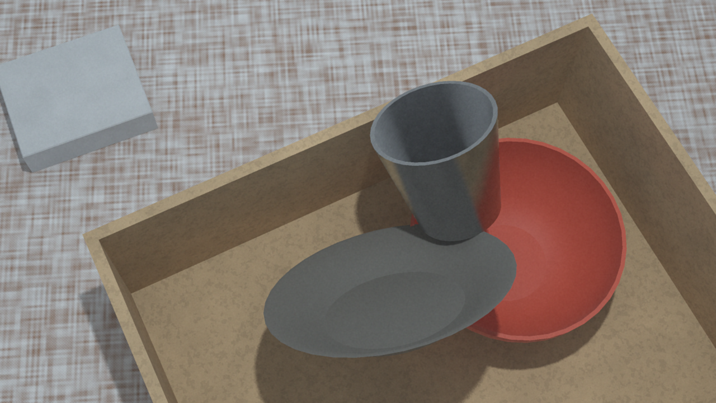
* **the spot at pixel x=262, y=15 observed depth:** 89.9 centimeters
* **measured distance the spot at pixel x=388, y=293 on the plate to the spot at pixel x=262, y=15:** 31.3 centimeters
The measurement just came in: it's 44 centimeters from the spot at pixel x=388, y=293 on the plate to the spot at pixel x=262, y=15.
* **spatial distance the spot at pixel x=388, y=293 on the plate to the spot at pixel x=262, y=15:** 44 centimeters
